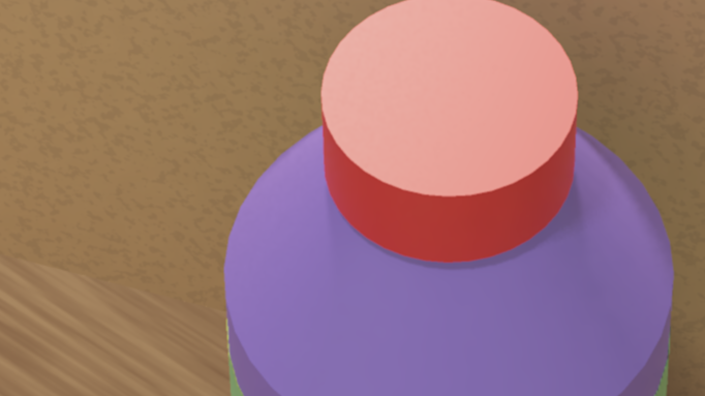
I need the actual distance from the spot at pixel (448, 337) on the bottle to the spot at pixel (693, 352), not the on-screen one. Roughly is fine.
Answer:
10cm
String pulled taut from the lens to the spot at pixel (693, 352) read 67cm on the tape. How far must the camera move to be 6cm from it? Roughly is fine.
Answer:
61cm
